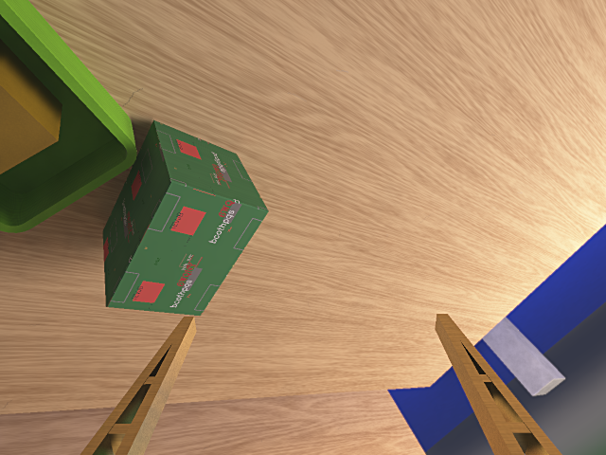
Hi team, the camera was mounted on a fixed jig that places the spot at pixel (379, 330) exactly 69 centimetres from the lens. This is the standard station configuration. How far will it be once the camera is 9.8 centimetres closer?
59.2 centimetres.
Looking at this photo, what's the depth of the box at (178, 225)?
About 26.5 centimetres.
